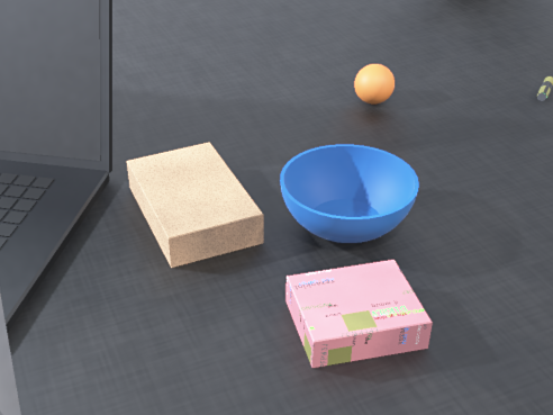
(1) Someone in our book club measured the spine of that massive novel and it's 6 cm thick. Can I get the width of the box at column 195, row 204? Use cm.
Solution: 8.9 cm
